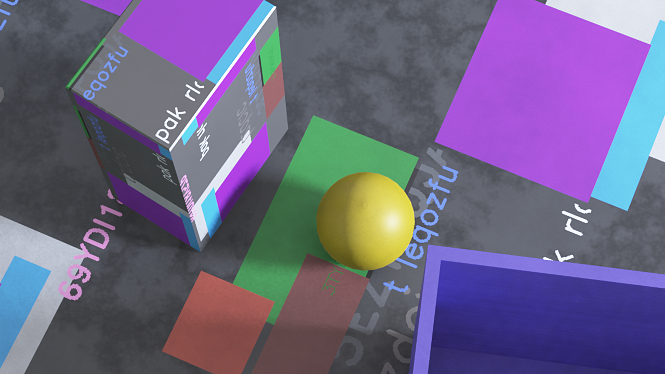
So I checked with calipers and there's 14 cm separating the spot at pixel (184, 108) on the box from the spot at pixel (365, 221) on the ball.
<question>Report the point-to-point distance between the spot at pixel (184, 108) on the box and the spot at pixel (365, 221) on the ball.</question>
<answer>14 cm</answer>
